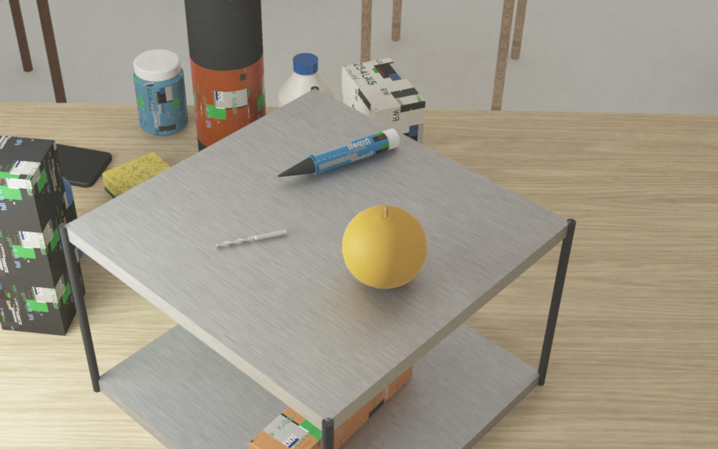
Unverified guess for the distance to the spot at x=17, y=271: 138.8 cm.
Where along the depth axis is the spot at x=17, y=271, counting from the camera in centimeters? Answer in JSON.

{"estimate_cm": 103.7}

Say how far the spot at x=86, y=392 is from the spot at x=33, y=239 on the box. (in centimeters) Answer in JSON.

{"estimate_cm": 16.1}

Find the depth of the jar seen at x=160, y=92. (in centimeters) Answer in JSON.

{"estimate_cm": 132.7}

